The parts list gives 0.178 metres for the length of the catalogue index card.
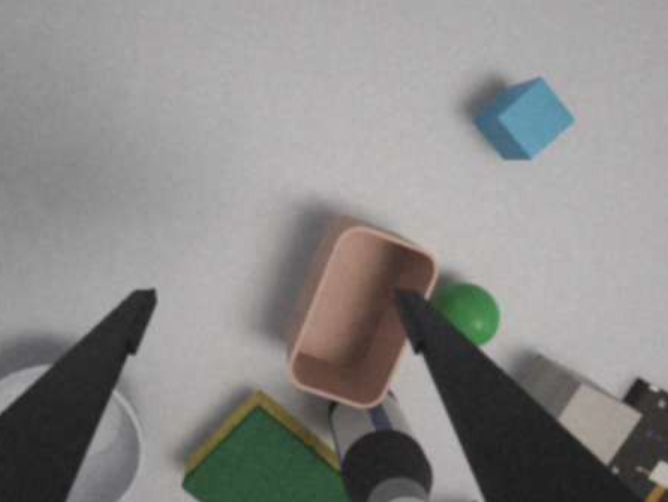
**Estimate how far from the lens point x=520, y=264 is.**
approximately 0.308 metres

